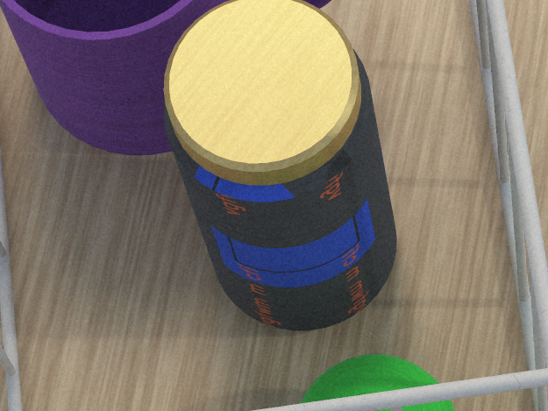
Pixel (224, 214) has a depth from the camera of 89.6 cm.
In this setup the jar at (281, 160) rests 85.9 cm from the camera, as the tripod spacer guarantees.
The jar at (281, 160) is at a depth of 85.9 cm.
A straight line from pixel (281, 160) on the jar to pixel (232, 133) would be 1.8 cm long.
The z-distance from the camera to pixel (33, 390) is 99.5 cm.
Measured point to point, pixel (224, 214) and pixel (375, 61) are 15.5 cm apart.
